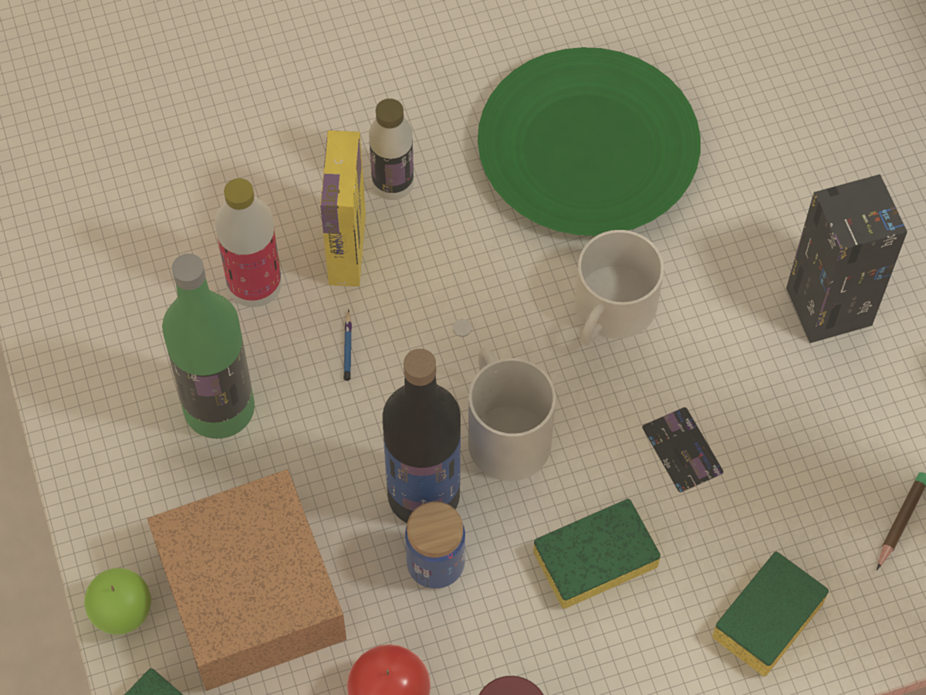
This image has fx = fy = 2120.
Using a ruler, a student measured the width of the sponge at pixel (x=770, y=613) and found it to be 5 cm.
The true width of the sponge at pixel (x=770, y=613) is 5 cm.
